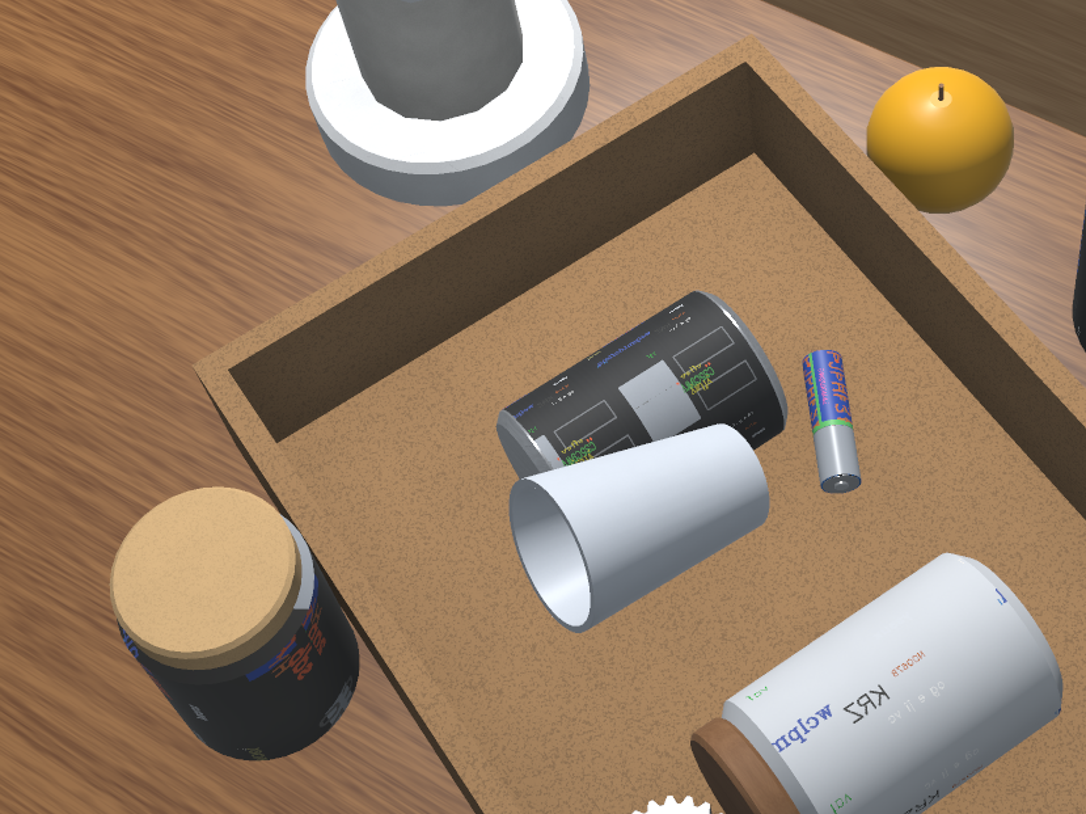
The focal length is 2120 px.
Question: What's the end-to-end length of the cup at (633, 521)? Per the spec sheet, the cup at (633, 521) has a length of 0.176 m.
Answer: 0.176 m

